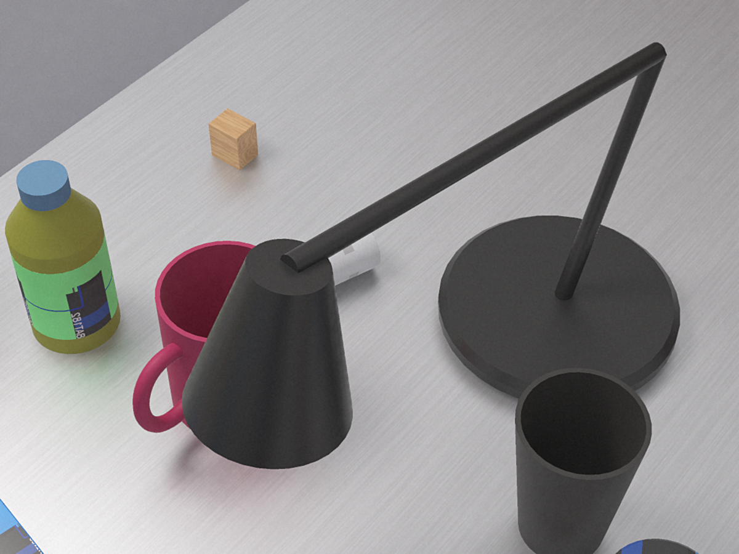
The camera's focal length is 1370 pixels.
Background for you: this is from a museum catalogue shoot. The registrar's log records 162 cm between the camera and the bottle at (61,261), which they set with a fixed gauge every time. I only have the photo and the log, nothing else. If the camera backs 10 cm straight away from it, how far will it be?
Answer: 172 cm.
